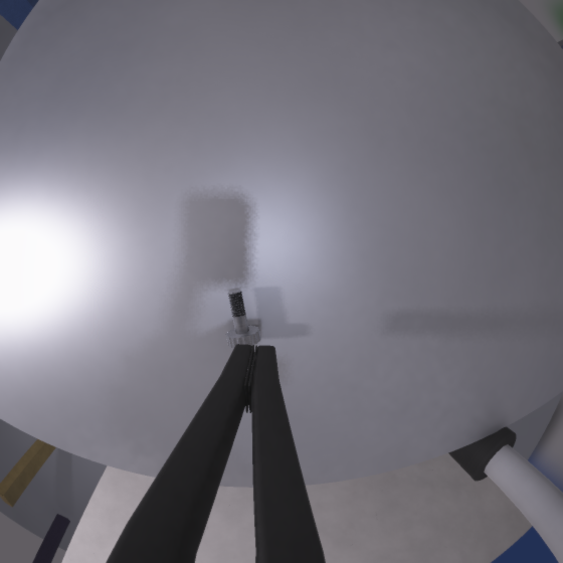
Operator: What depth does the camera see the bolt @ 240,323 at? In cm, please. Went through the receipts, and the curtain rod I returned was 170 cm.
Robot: Roughly 13.6 cm.
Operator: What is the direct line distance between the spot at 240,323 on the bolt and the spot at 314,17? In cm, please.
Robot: I get 23.3 cm.
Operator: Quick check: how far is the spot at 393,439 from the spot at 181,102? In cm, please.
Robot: Somewhere around 30.7 cm.
